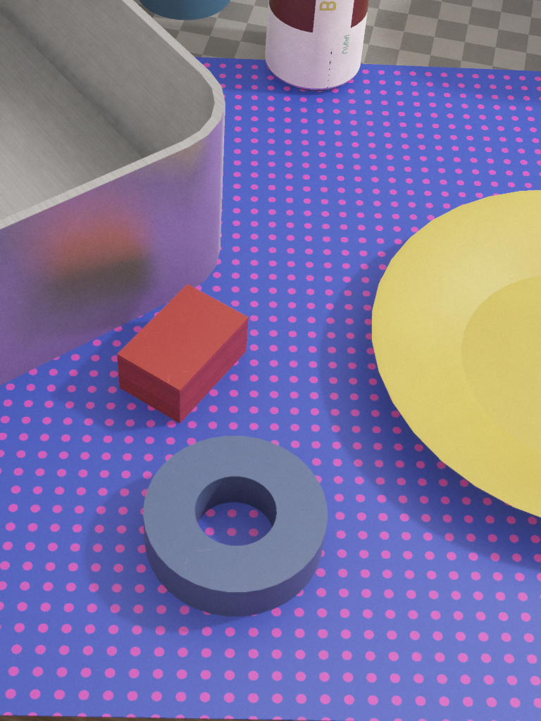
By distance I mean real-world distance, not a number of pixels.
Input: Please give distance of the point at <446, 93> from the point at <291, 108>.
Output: 88 millimeters.
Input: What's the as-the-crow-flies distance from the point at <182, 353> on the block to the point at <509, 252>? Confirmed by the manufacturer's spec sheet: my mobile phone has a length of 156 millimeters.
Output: 174 millimeters.
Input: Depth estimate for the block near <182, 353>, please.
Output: 532 millimeters.
